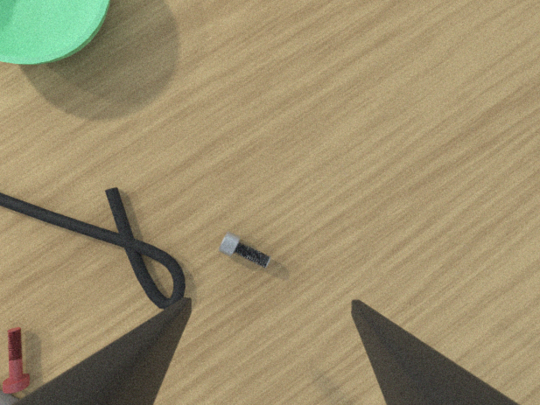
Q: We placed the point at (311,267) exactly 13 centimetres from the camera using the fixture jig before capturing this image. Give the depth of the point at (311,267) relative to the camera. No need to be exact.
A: Depth: 13 centimetres.
